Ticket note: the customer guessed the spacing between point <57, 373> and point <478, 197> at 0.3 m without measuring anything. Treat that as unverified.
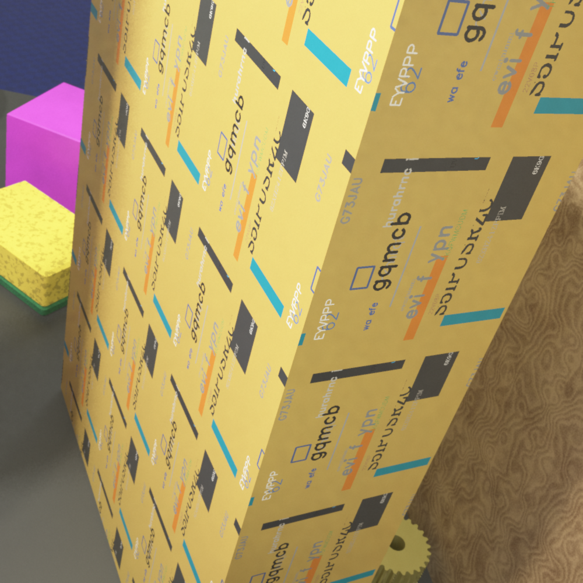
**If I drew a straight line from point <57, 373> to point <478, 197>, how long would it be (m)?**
0.32

